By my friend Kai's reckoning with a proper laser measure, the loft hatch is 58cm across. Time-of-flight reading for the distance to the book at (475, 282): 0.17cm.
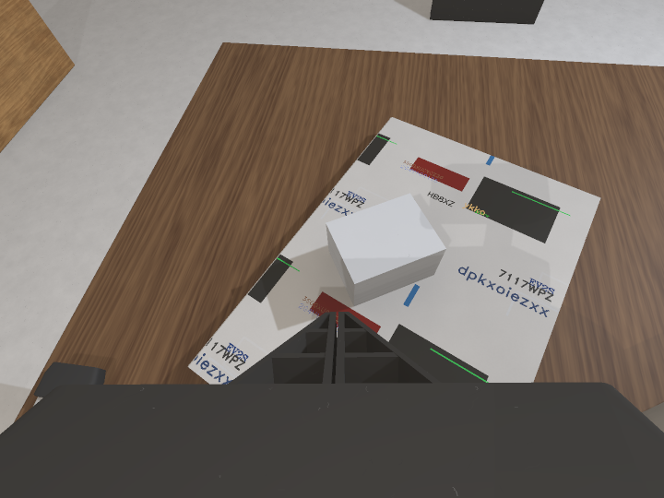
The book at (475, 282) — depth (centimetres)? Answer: It looks closer to 20.5cm, so I'd double-check that 0.17cm.
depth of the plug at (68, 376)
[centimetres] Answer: 19.4cm.
